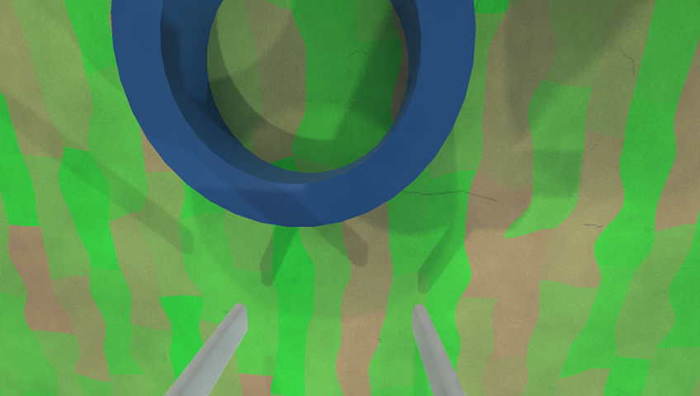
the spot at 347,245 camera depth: 0.118 m
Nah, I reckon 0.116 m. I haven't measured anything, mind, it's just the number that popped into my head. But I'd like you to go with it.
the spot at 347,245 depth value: 0.118 m
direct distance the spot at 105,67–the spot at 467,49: 0.132 m
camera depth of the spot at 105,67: 0.106 m
